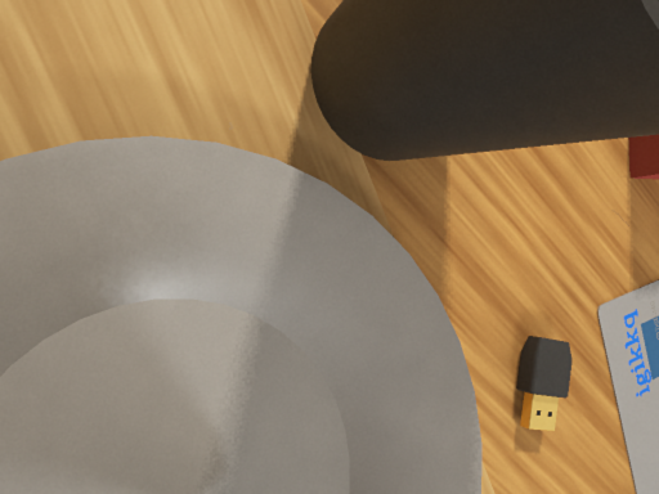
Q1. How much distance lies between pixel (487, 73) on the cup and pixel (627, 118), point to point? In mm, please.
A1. 26

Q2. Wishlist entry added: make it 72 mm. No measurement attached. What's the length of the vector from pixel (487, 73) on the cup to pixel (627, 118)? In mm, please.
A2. 26

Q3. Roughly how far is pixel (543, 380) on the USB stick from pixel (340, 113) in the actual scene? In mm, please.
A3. 114

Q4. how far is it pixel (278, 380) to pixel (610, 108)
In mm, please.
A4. 111

